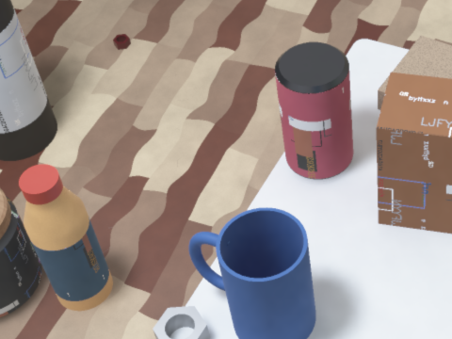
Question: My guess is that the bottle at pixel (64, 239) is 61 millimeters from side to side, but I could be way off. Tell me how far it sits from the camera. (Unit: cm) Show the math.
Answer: Actual size ~ 4.8 cm
Opposite edges: (34, 249), (91, 224)
Size in the image = sqrt((91 - 34)**2 + (249 - 224)**2) = 62 px
Focal length ~ 940 px
Depth = focal length * actual size / size in the image = 940 * 4.8 / 62 = 72.8 cm
